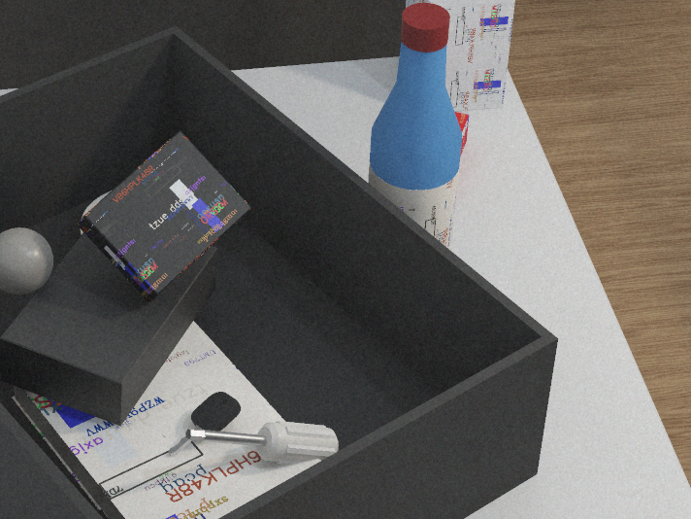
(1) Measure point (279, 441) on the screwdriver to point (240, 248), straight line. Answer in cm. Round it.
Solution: Approximately 24 centimetres
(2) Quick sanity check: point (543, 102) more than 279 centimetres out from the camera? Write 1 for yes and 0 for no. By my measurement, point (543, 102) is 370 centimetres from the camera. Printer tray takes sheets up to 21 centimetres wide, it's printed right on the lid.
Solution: 1
